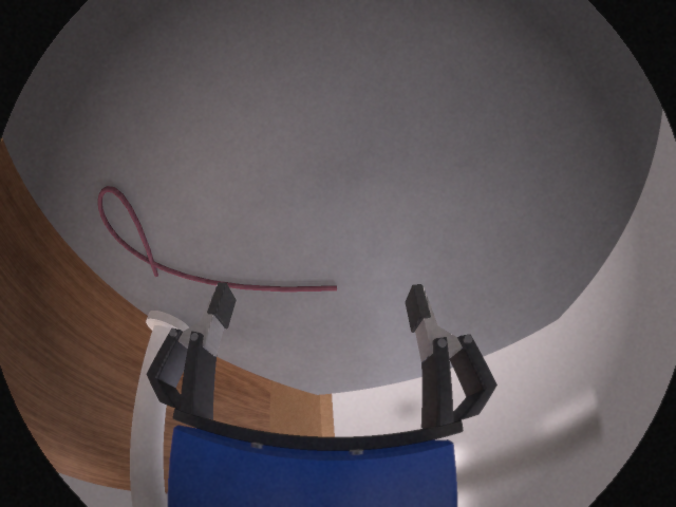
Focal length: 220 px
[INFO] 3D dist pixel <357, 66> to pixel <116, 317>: 733 mm
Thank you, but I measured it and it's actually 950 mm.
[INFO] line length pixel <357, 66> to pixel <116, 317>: 950 mm
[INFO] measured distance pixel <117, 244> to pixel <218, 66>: 310 mm
